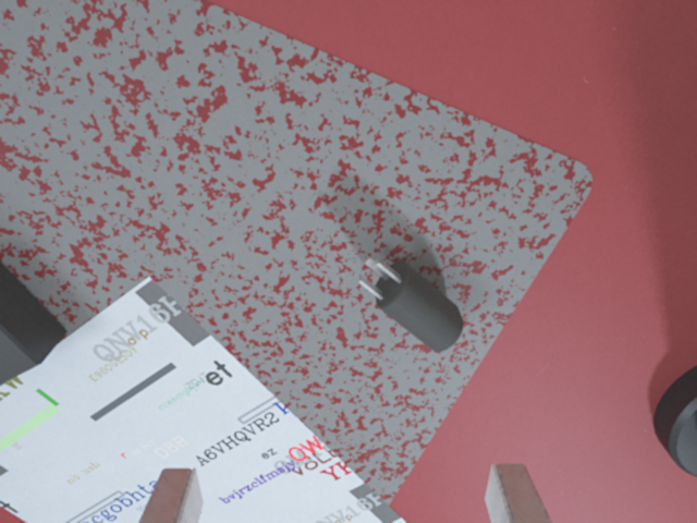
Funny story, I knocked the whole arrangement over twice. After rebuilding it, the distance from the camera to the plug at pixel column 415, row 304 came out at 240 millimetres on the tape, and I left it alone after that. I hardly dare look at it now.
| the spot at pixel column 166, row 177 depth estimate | 242 millimetres. |
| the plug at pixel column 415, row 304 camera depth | 240 millimetres. |
